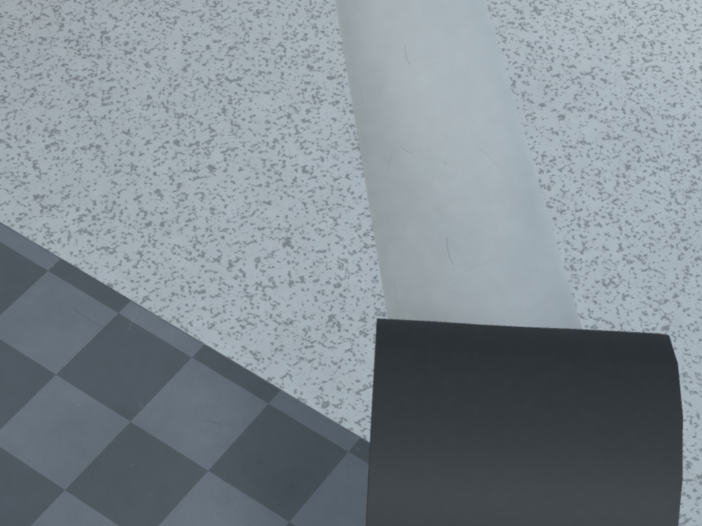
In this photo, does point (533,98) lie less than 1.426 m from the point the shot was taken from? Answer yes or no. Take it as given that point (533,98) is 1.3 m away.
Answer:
yes
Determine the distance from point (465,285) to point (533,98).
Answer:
1.032 m
